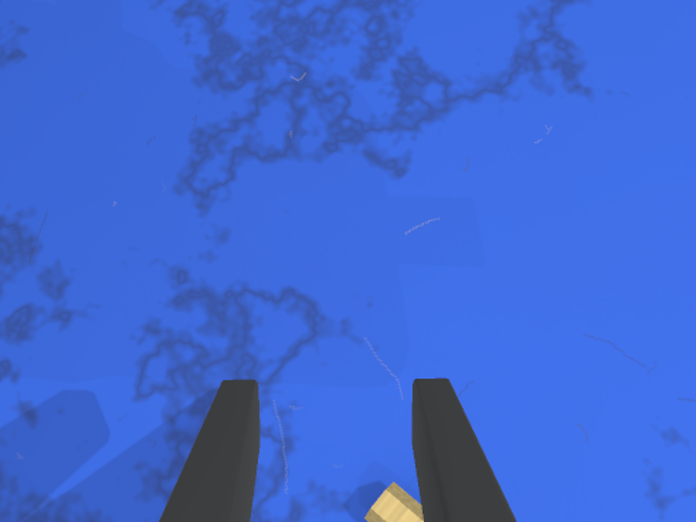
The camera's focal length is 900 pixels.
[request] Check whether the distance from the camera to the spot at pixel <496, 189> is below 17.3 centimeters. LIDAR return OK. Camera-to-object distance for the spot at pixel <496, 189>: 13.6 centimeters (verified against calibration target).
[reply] yes
